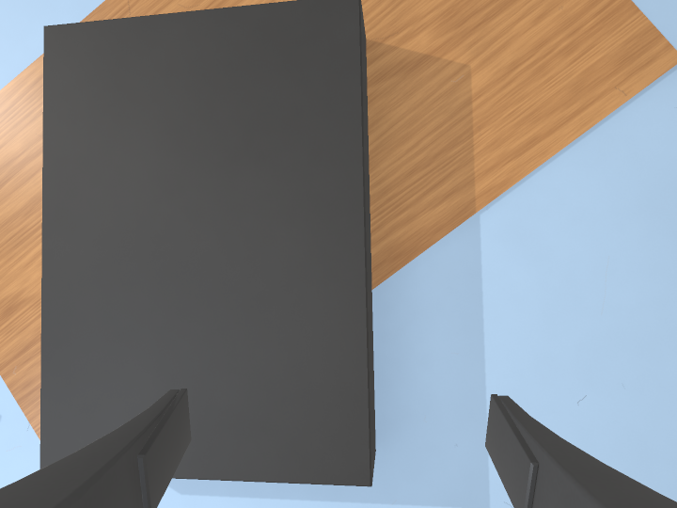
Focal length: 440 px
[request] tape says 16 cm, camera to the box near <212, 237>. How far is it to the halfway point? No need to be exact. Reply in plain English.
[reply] Going by the figure you gave, it's 8 cm.
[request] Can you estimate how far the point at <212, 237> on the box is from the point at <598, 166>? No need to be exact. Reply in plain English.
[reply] 15 cm
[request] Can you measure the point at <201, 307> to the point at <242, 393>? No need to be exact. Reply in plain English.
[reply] 3 cm
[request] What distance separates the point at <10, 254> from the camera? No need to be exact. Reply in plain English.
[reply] Depth: 21 cm.
